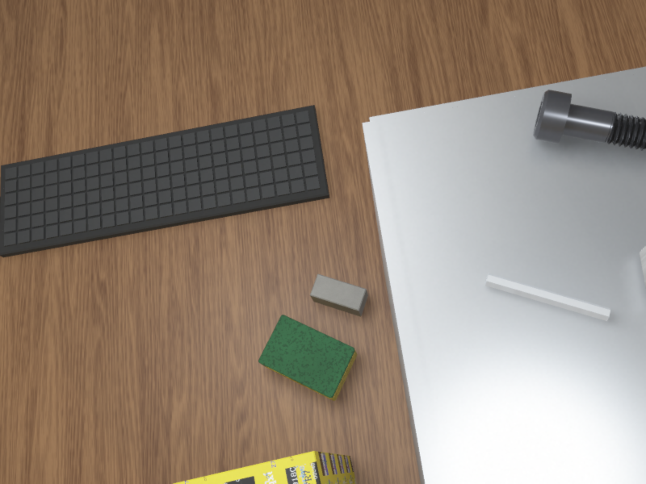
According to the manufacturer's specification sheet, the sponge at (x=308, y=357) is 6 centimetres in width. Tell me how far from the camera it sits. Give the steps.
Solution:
True size ~ 6.0 cm (given)
Edge pixels: (296, 382), (320, 332)
Size in the image = sqrt((320 - 296)**2 + (382 - 332)**2) = 55 px
Focal length ~ 670 px
Distance = focal length * true size / size in the image = 670 * 6.0 / 55 = 73.1 cm
